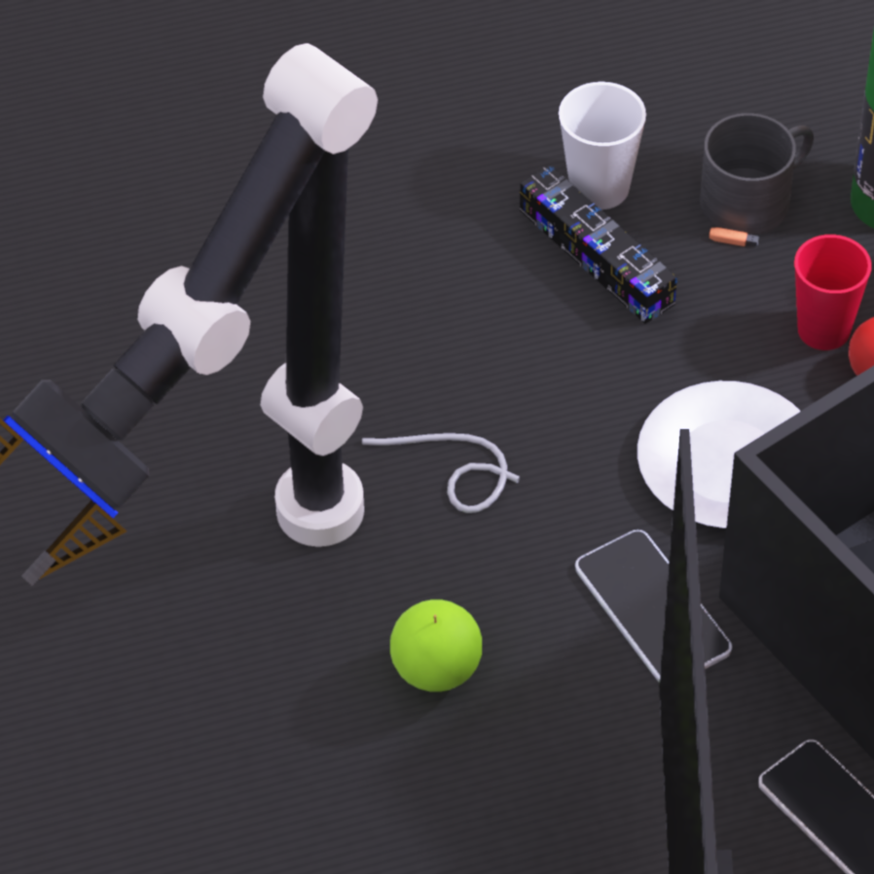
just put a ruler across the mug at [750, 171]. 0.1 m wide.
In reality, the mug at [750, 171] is 0.1 m wide.
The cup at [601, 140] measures 0.08 m across.
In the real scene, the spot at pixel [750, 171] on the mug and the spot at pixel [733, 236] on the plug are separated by 0.11 m, point to point.
